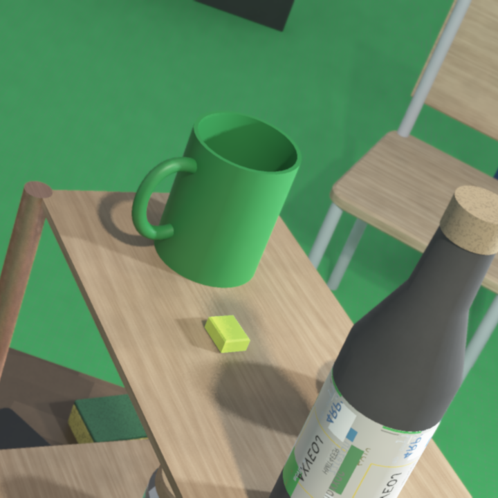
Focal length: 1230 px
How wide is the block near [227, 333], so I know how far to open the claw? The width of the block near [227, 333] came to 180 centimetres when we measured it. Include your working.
180 centimetres can't be right, so I'll go by the picture.
Distance ≈ 79.8 cm
Endpoints: (214, 342), (239, 325)
Apparent span = √((239 - 214)² + (342 - 325)²) = 30 px
Actual span = distance · apparent span / focal length = 79.8 · 30 / 1230 = 1.9 cm
